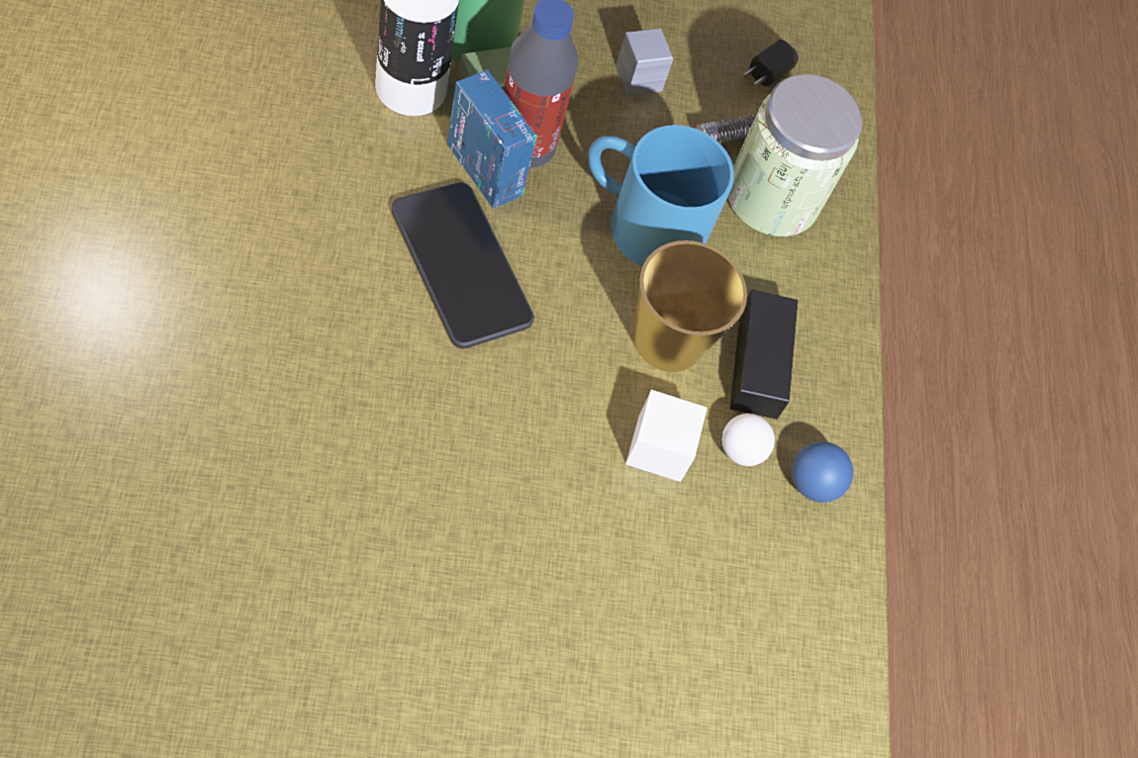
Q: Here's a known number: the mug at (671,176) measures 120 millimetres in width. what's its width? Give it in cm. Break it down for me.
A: Physical span ≈ 12.0 cm (given)
So the width is 12.0 cm.
